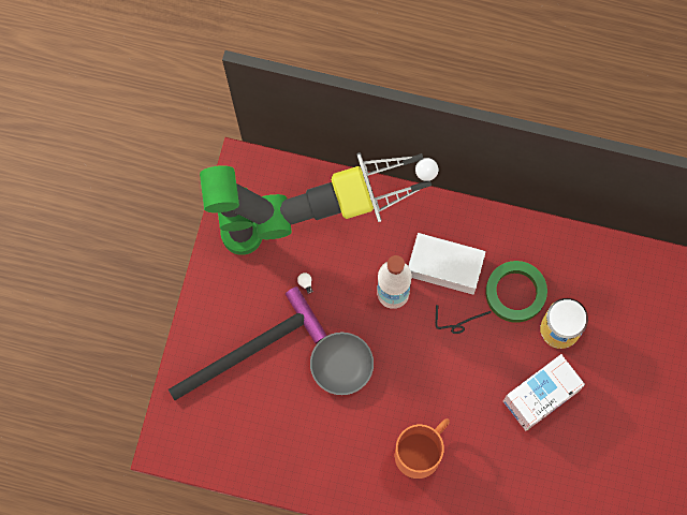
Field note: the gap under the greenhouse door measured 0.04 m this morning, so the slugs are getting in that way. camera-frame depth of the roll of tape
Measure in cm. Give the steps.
Real size ≈ 11.1 cm
Edges: (494, 270), (537, 312)
Size in the image = sqrt((537 - 494)^2 + (312 - 270)^2) = 60 px
Focal length ≈ 1490 px
Depth = focal length * real size / size in the image = 1490 * 11.1 / 60 = 275.6 cm
